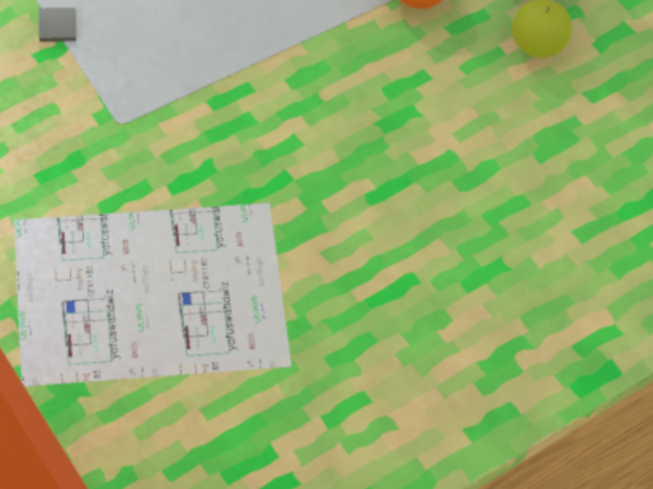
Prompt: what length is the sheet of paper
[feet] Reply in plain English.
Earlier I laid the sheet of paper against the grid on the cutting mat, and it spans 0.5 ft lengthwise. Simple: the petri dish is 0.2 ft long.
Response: No need to estimate: it's 0.5 ft.

